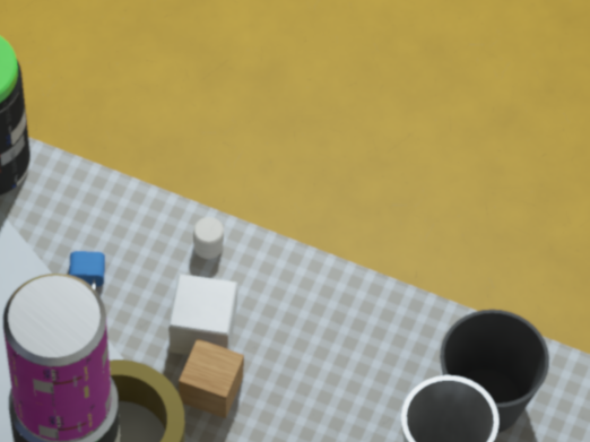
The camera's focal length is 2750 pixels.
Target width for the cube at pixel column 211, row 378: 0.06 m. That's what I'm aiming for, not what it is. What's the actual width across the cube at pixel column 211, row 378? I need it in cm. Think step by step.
Distance ≈ 213.3 cm
Opposite edges: (184, 369), (237, 387)
Size in the image = √((237 − 184)² + (387 − 369)²) = 56 px
Physical size = distance × size in the image ÷ focal length = 213.3 × 56 ÷ 2750 = 4.3 cm
